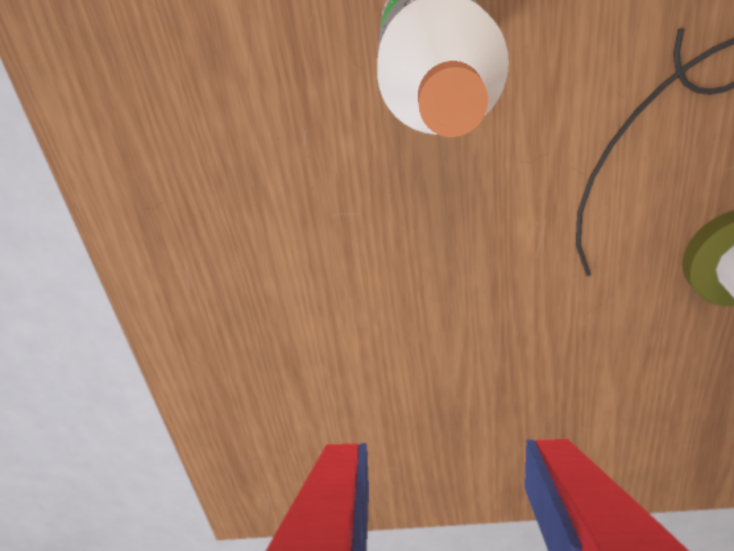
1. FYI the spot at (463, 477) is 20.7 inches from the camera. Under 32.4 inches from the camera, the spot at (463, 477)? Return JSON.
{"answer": true}
